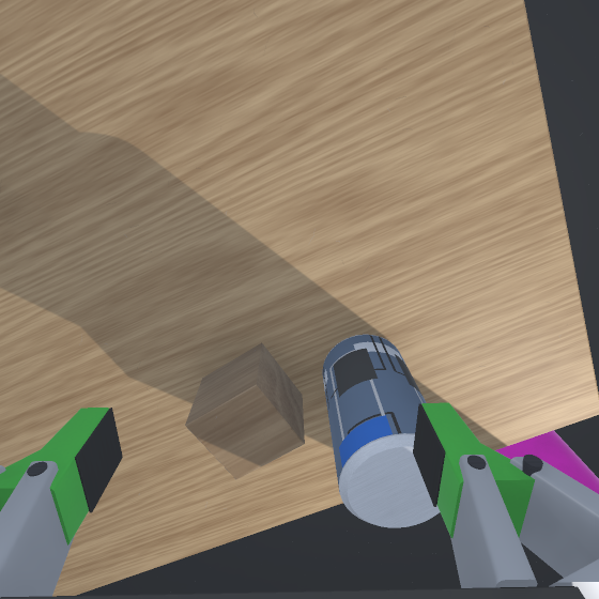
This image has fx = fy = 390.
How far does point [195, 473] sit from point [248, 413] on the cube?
Straight line: 0.141 metres.
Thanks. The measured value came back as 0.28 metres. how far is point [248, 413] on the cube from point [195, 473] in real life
I'll go with the given 0.28 metres.
